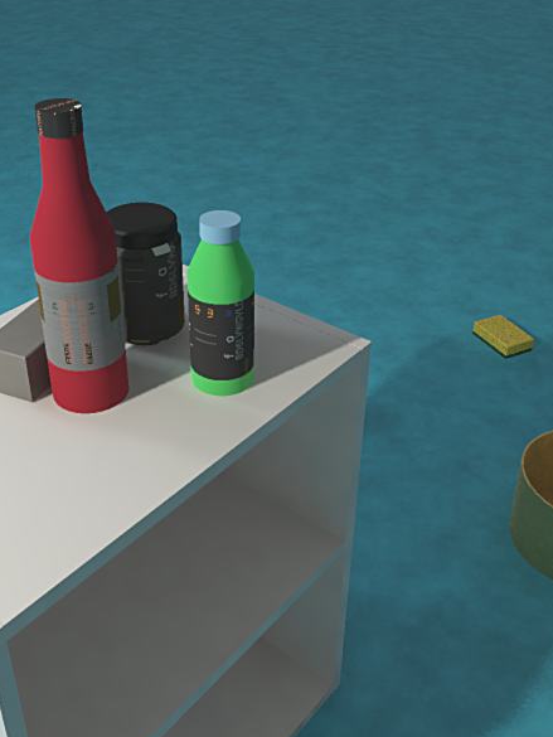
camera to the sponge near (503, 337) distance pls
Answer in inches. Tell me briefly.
About 63.8 inches from the camera.
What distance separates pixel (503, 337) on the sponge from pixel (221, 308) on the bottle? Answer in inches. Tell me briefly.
Just about 41.8 inches.
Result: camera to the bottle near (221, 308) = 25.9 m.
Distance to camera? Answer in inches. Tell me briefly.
Roughly 25.9 inches. The 25.9 m figure must have the wrong number or unit.
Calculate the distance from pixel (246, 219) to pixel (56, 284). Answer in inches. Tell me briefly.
approx 58.3 inches
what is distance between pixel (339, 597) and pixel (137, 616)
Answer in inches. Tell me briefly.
Roughly 9.2 inches in a straight line.
